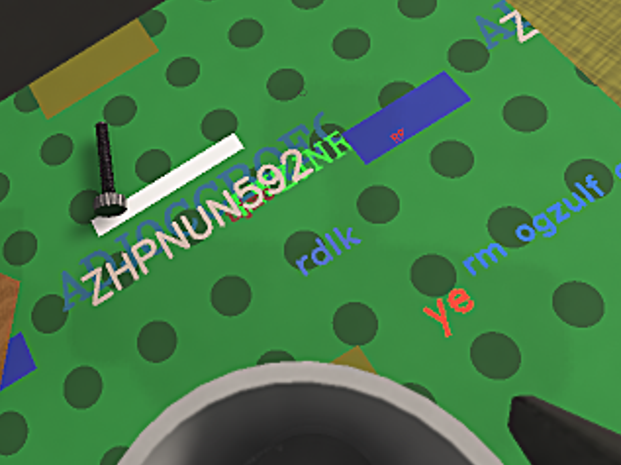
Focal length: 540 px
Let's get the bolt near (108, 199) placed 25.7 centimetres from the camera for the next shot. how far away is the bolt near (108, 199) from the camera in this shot 18.3 centimetres
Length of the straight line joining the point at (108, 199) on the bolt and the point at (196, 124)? 4.6 centimetres
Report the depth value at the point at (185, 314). 18.1 centimetres
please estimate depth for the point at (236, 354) 17.7 centimetres
